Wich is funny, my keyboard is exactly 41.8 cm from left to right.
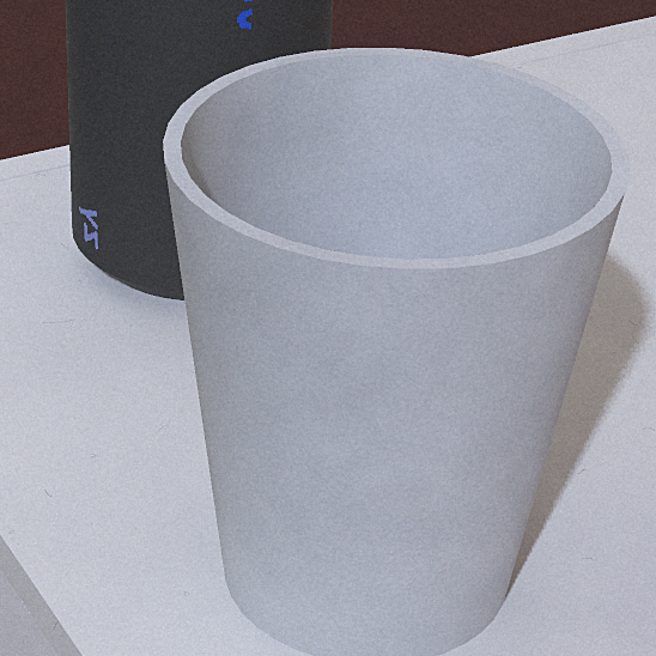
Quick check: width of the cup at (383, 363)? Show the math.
Distance ≈ 35.6 cm
Opposite edges: (185, 294), (560, 405)
Span in pixels = √((560 − 185)² + (405 − 294)²) = 391 px
Focal length ≈ 2070 px
True span = distance × span in pixels / focal length = 35.6 × 391 / 2070 = 6.7 cm
